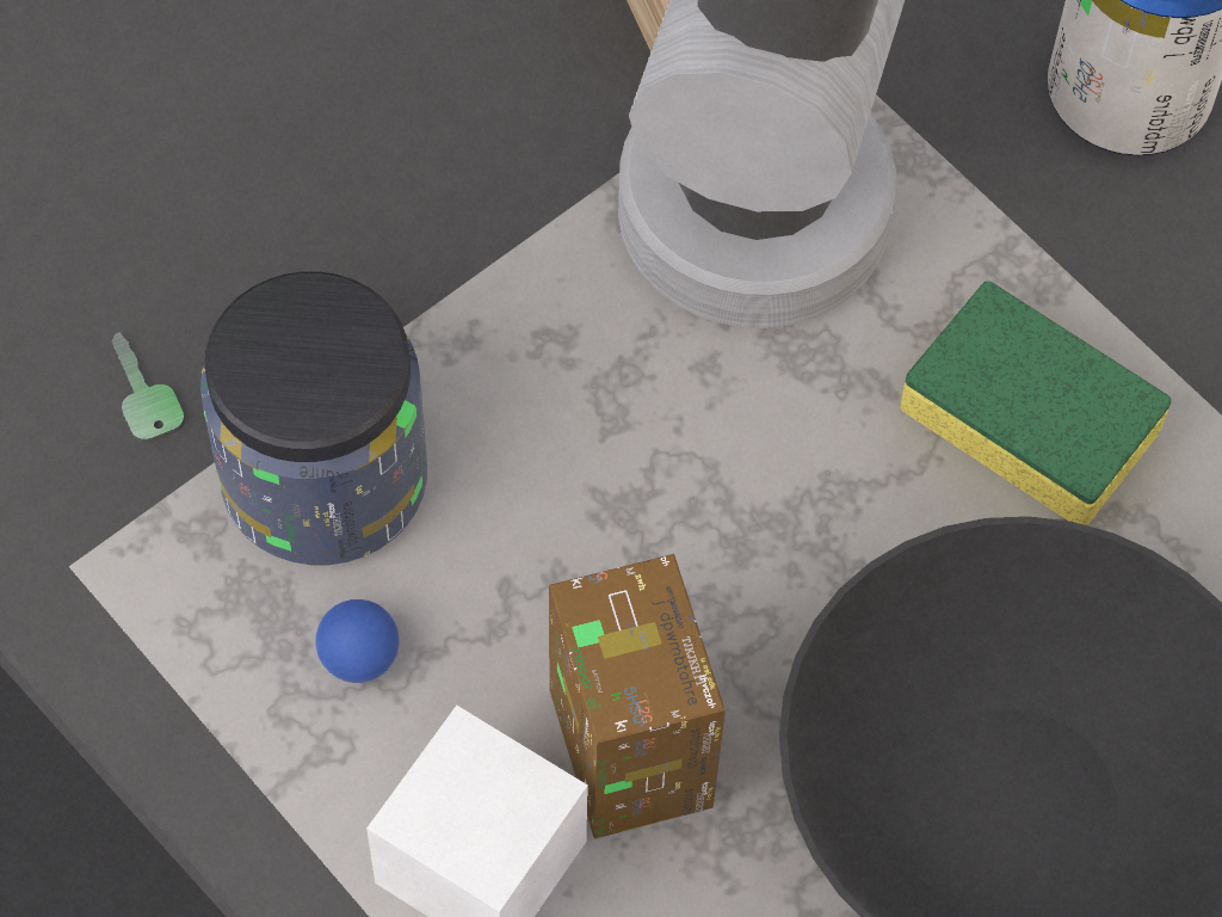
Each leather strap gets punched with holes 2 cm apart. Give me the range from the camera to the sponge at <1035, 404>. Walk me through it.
Actual size ≈ 6.6 cm
Opposite edges: (989, 469), (1076, 337)
Size in pixels = sqrt((1076 - 989)^2 + (469 - 337)^2) = 158 px
Focal length ≈ 3020 px
Distance from the camera = focal length * actual size / size in pixels = 3020 * 6.6 / 158 = 126.2 cm
